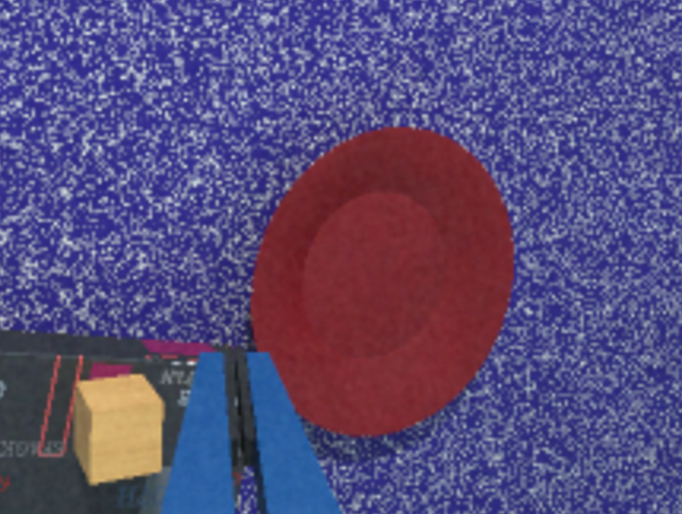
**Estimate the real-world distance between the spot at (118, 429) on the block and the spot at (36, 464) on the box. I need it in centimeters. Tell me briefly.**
4.3 cm

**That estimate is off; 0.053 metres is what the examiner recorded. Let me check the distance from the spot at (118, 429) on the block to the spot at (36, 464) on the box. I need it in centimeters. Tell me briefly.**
You said it's 5.3 cm.

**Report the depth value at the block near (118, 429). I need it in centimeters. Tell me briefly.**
The camera is 34.5 cm from the block near (118, 429).

